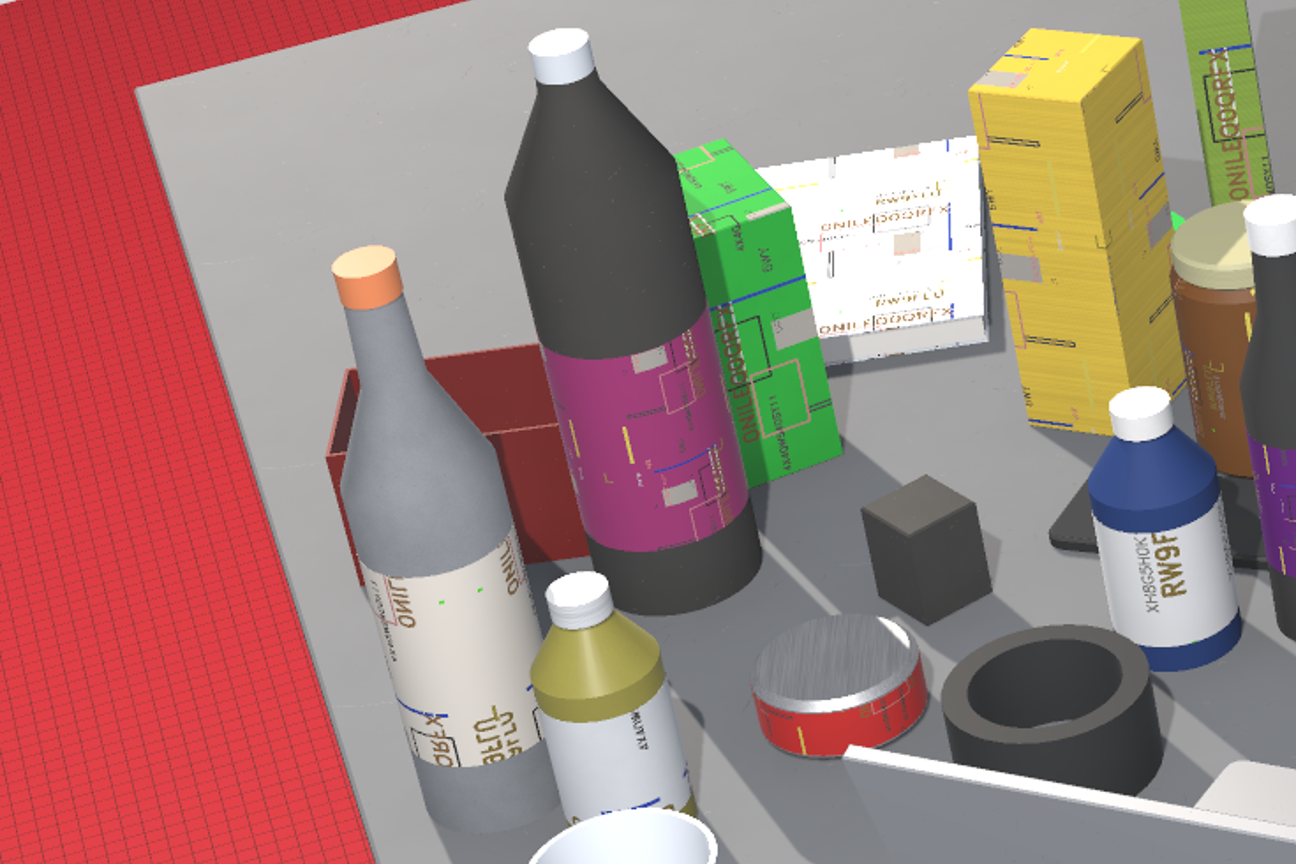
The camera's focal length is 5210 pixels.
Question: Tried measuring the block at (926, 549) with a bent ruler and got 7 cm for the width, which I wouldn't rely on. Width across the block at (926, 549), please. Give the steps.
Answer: Depth ≈ 265.0 cm
Edges: (871, 561), (981, 538)
Apparent size = √((981 - 871)² + (561 - 538)²) = 112 px
True size = depth · apparent size / focal length = 265.0 · 112 / 5210 = 5.7 cm
